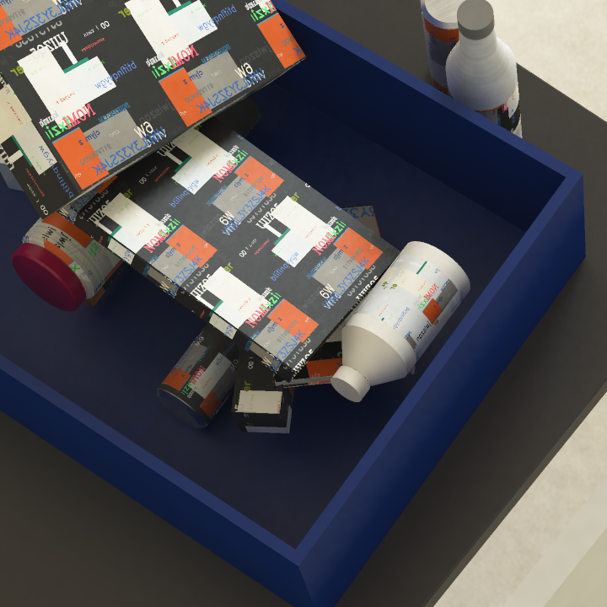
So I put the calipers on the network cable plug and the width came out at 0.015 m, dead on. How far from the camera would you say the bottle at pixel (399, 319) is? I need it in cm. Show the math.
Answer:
Real span ≈ 6.4 cm
Opposite edges: (363, 301), (426, 348)
Apparent span = √((426 - 363)² + (348 - 301)²) = 79 px
Focal length ≈ 2660 px
Distance = focal length × real span / apparent span = 2660 × 6.4 / 79 = 215.5 cm
